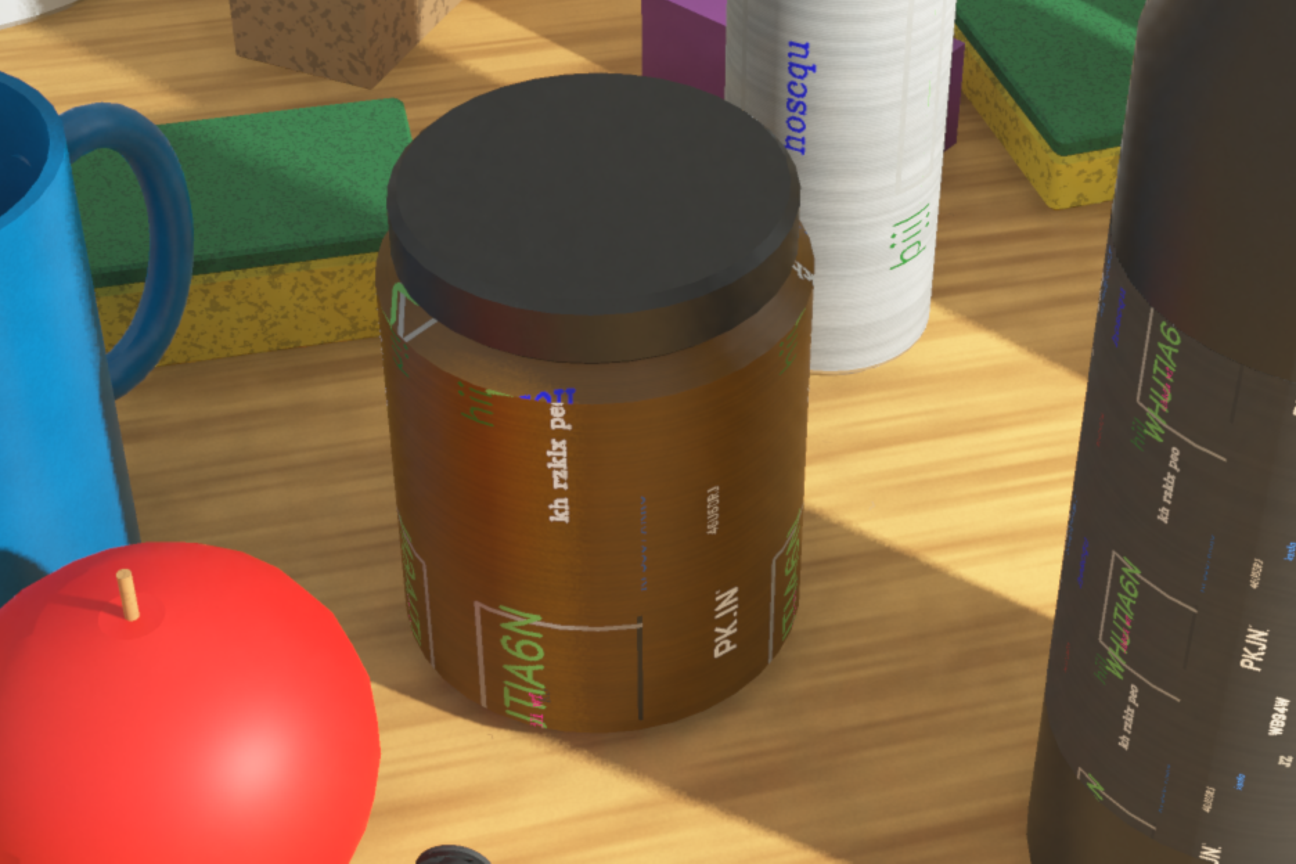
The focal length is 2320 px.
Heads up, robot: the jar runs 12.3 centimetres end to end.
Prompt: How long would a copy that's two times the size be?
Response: 24.6 centimetres

